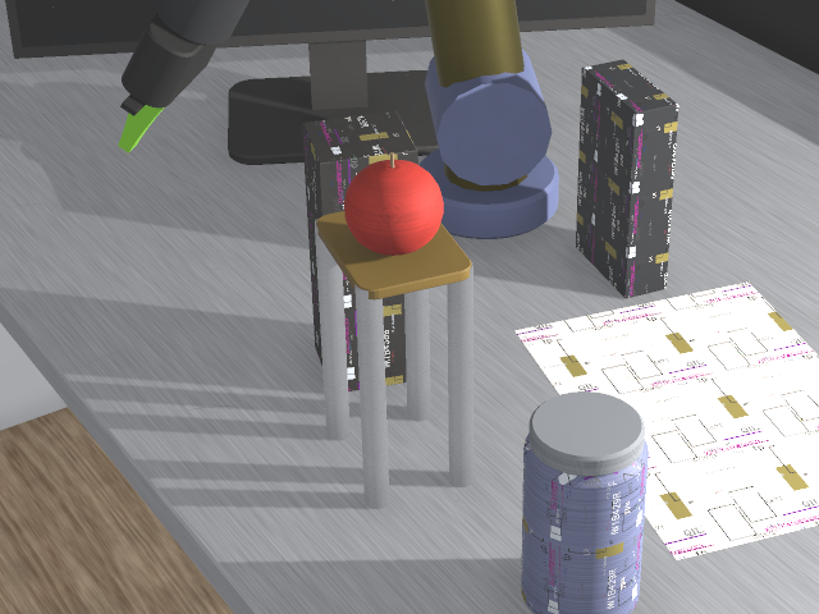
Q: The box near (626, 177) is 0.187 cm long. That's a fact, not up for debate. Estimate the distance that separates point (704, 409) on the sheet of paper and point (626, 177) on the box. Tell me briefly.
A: My estimate is 0.203 m.
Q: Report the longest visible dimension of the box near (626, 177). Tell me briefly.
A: It looks closer to 0.187 m, so I'd double-check that 0.187 cm.
